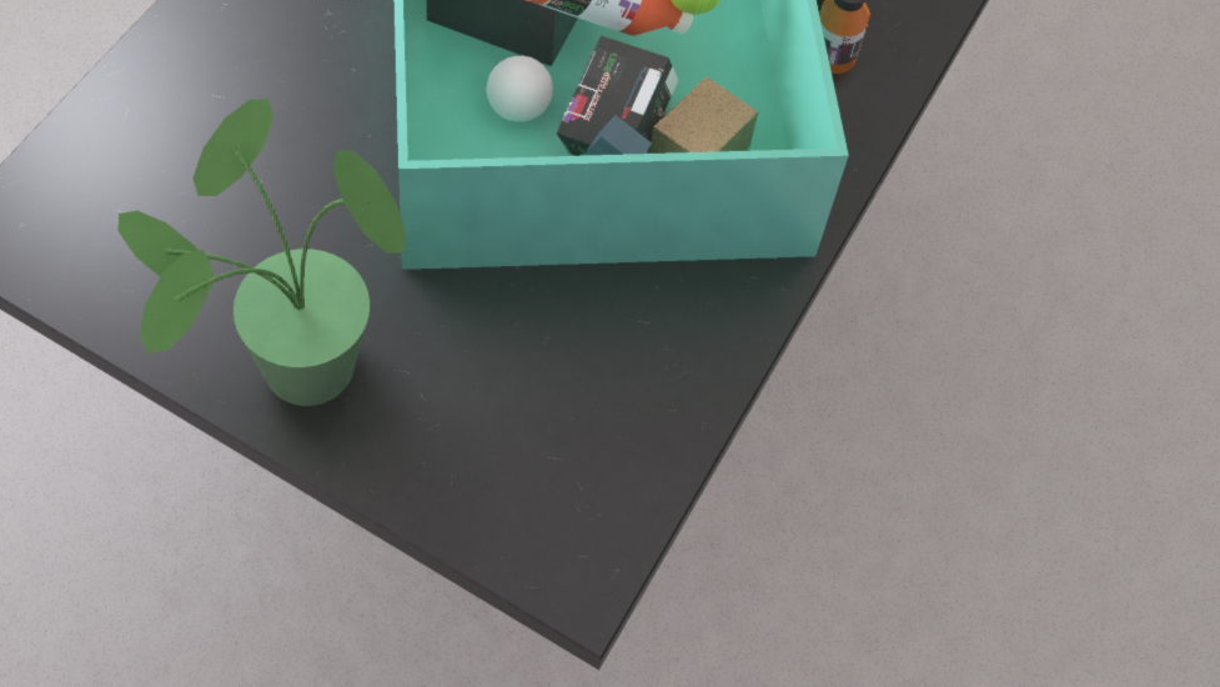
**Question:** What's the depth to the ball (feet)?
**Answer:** 5.7 feet

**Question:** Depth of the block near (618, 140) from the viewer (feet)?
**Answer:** 5.4 feet

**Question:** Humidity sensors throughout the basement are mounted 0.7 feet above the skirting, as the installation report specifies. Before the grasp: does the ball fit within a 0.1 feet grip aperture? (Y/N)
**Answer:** N

